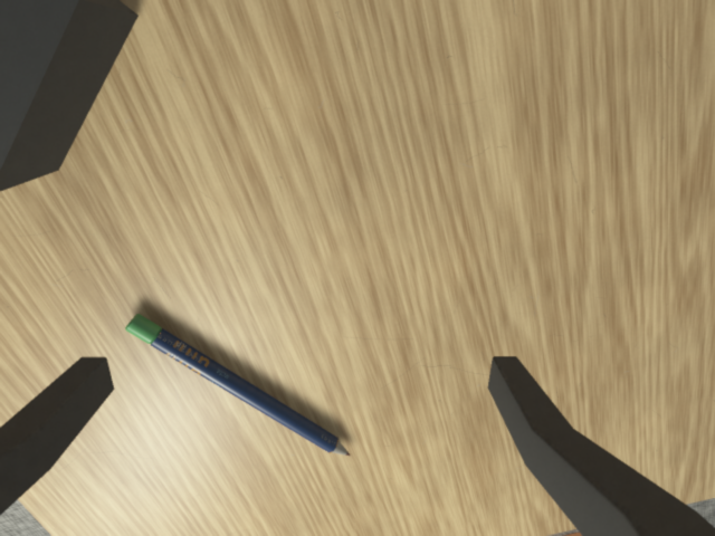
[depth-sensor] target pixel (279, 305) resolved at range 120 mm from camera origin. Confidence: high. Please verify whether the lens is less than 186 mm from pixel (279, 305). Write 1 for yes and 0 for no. 1
